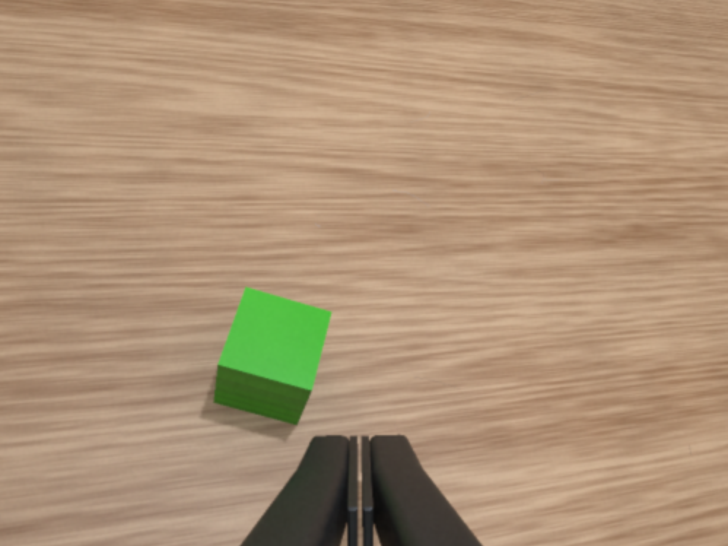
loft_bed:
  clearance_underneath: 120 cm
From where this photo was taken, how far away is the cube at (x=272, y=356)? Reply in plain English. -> Seen from the camera, the cube at (x=272, y=356) lies at a depth of 15.8 cm.
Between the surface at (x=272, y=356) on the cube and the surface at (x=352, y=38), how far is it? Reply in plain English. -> Straight-line distance, the surface at (x=272, y=356) on the cube to the surface at (x=352, y=38): 17.8 cm.
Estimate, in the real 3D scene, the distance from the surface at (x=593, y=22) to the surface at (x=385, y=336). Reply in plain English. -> The segment joining the surface at (x=593, y=22) and the surface at (x=385, y=336) has a length of 24.3 cm.
